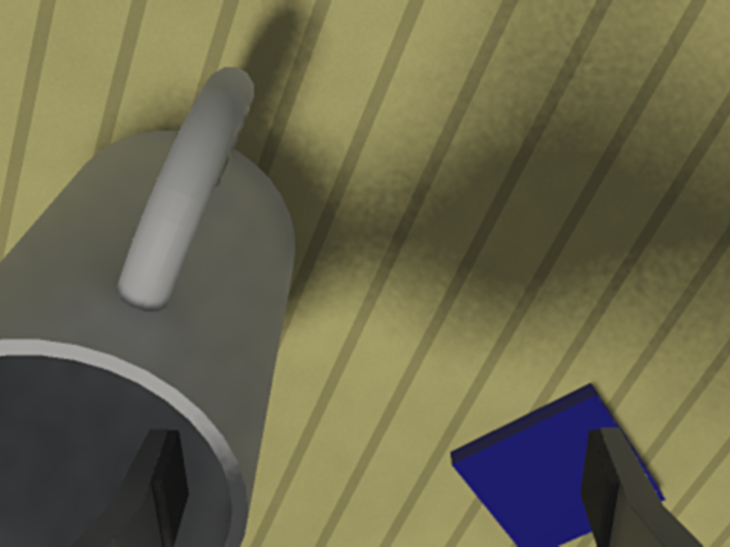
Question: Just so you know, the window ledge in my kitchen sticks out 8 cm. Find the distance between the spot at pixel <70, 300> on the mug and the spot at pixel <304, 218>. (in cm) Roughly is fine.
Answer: Around 10 cm

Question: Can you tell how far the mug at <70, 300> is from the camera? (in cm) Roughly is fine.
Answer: Around 14 cm

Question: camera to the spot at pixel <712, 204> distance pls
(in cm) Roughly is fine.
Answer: Around 24 cm

